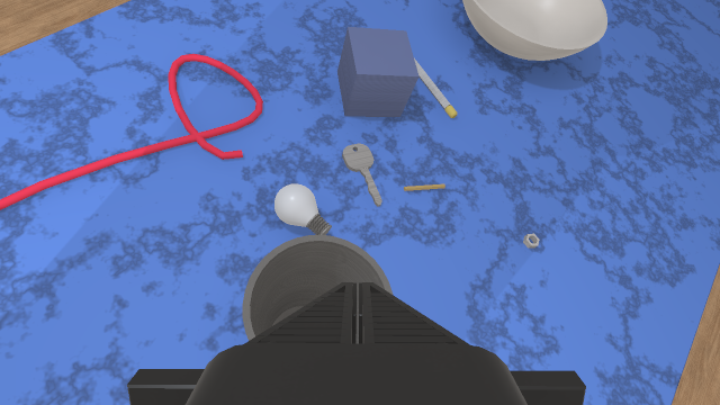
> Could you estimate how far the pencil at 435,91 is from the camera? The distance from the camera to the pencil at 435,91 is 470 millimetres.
Depth: 470 millimetres.
